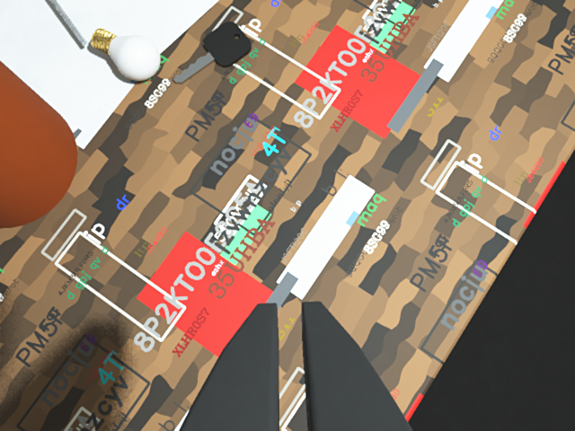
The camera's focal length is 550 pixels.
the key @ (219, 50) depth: 36.1 centimeters.
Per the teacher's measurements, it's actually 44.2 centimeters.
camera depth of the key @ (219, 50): 44.2 centimeters.
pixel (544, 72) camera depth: 43.7 centimeters.
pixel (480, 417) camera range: 137.3 centimeters.
